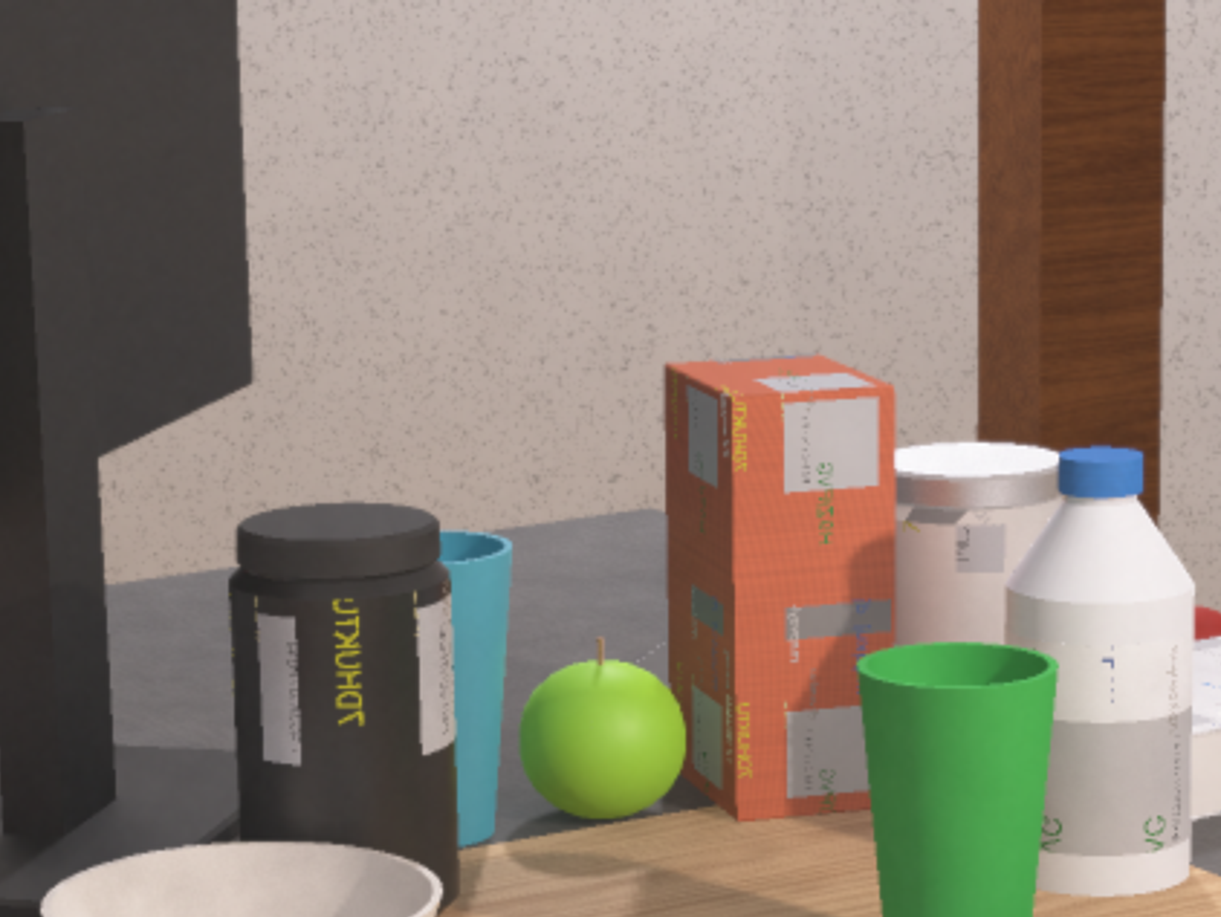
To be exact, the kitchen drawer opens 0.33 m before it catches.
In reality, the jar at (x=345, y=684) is 0.08 m wide.
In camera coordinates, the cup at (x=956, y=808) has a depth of 1.23 m.
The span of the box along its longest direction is 0.18 m.
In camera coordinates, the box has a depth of 1.45 m.
